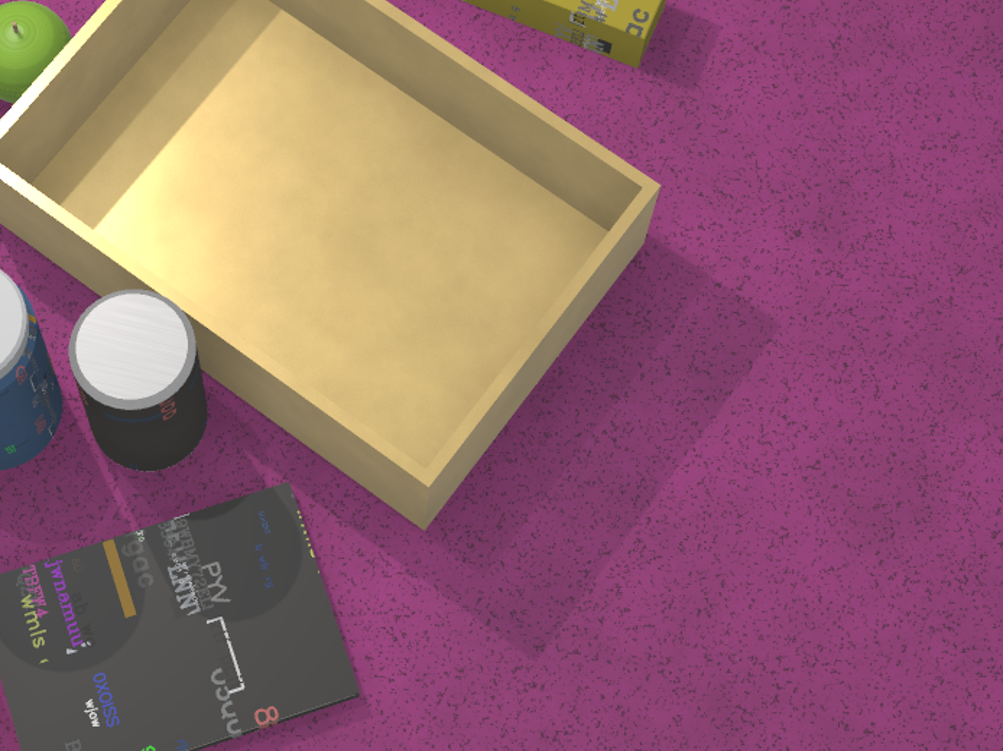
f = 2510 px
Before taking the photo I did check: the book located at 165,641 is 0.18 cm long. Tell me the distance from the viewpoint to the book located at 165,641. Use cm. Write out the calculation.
0.18 cm can't be right, so I'll go by the picture.
Actual size ≈ 18.0 cm
Edge pixels: (4, 693), (324, 587)
Size in pixels = √((324 − 4)² + (693 − 587)²) = 337 px
Depth = focal length × actual size / size in pixels = 2510 × 18.0 / 337 = 134.1 cm
